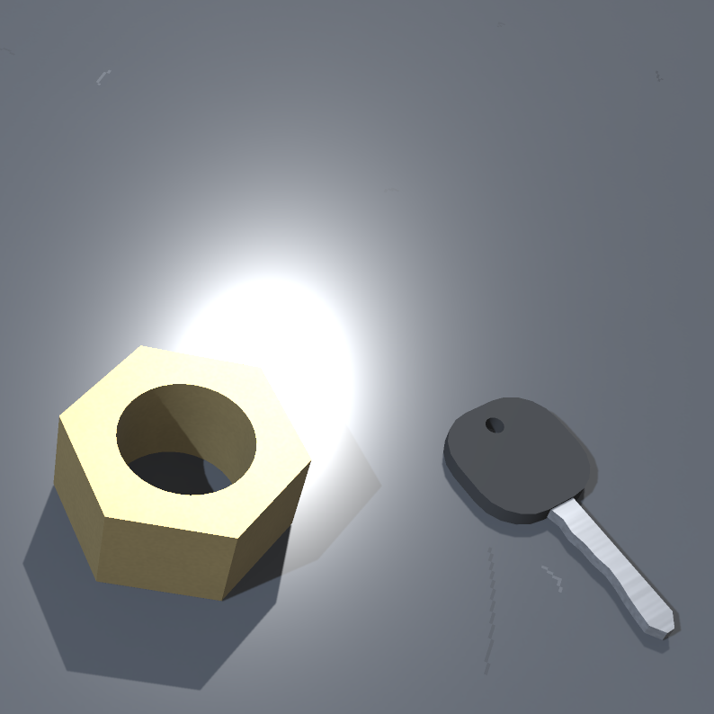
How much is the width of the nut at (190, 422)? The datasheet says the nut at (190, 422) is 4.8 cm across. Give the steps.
Real span ~ 4.8 cm (given)
Answer: 4.8 cm
